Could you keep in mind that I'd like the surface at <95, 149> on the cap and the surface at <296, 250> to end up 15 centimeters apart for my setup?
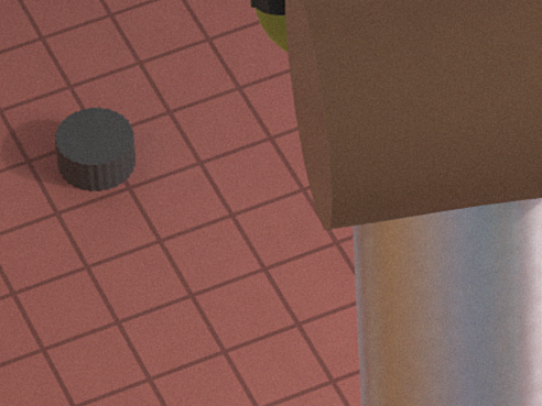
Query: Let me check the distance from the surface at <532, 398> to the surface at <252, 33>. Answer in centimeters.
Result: 67.6 cm.
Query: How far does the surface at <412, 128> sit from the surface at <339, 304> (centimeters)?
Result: 62.8 cm.
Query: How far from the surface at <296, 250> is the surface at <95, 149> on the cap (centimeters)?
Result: 13.2 cm.
